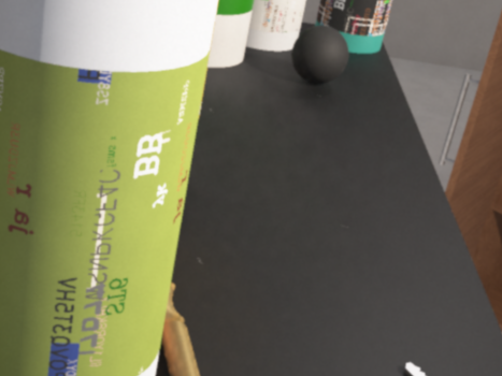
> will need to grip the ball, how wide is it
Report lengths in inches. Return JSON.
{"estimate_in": 1.6}
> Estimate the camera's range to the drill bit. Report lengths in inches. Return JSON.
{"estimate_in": 16.4}
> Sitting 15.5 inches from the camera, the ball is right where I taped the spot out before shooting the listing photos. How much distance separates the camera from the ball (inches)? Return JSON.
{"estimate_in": 15.5}
